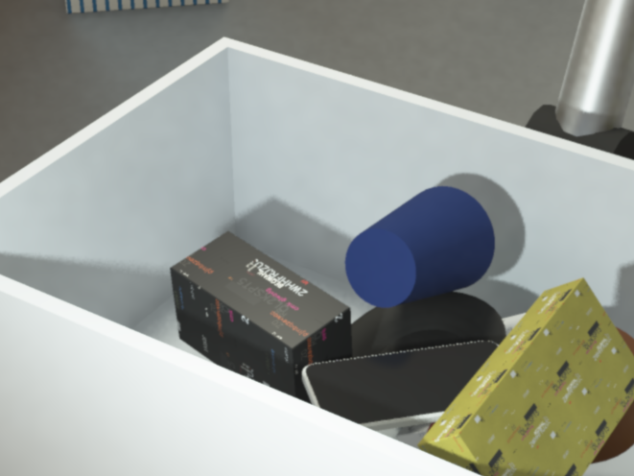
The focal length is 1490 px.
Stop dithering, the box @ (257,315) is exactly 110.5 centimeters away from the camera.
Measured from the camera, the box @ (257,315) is 110.5 centimeters away.
